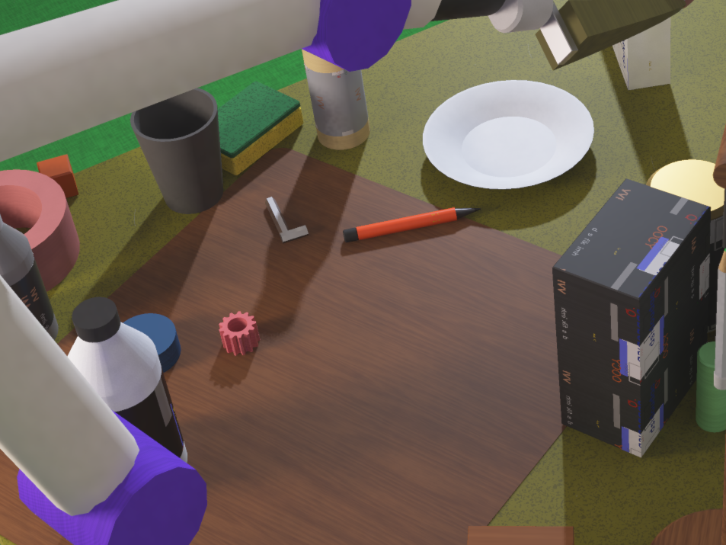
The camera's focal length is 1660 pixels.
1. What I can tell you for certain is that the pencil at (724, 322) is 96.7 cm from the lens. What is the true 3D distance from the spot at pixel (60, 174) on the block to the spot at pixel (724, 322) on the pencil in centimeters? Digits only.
95.6
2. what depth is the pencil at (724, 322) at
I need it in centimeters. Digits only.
96.7
